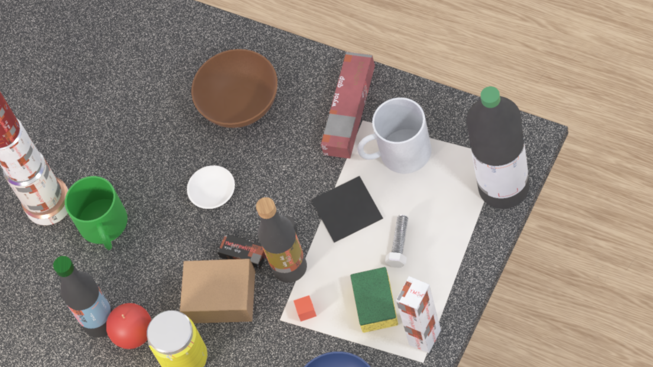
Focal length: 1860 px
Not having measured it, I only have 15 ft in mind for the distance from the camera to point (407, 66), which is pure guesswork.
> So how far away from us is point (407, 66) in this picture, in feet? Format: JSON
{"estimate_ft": 13.7}
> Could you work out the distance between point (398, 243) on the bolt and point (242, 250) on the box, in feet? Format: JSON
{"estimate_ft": 0.9}
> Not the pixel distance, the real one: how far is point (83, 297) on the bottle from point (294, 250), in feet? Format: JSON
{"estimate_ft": 1.2}
